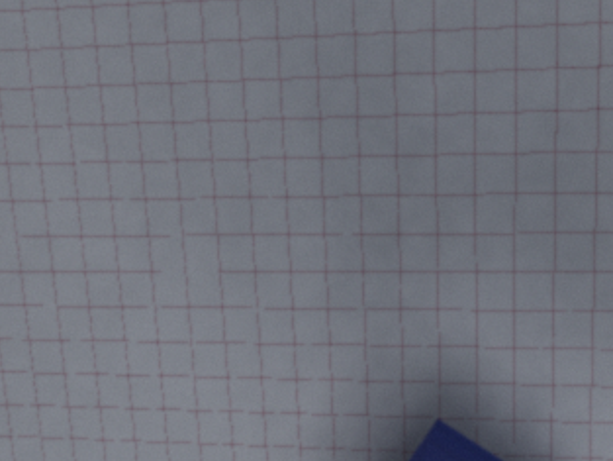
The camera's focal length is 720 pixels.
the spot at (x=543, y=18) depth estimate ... 166 mm
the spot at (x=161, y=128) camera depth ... 197 mm
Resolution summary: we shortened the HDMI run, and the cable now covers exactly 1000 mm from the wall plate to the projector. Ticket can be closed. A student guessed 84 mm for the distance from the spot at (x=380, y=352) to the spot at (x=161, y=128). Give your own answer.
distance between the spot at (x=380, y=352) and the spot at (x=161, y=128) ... 80 mm
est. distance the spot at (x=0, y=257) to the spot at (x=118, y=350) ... 41 mm
